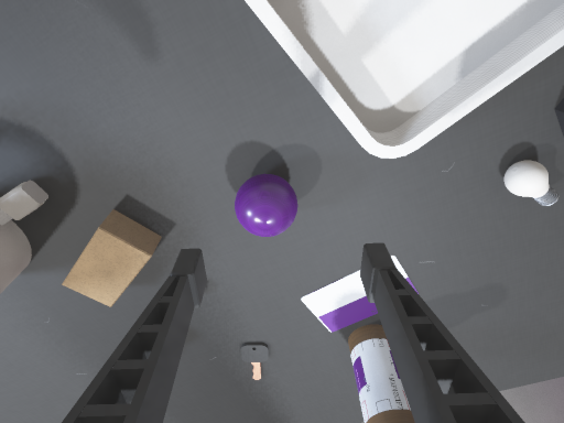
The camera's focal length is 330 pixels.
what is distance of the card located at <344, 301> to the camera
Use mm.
282
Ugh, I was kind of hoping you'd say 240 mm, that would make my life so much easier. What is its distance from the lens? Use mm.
282
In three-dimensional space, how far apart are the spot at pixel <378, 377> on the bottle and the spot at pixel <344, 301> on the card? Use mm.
62
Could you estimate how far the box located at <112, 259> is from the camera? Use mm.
227
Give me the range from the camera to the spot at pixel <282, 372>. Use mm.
339
